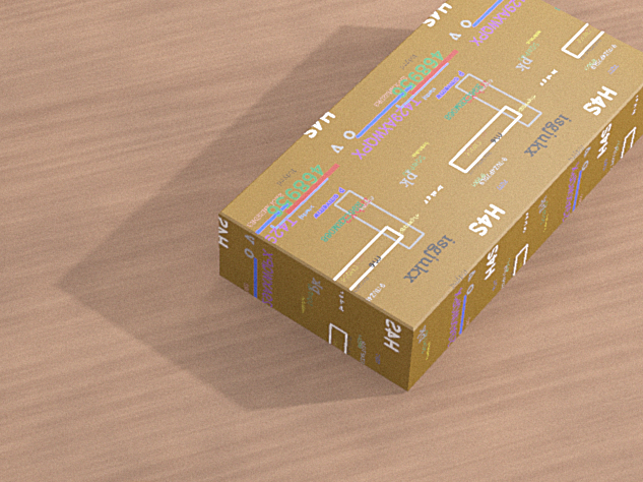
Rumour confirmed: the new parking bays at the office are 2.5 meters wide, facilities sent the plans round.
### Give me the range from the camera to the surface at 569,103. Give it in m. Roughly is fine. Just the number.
0.8

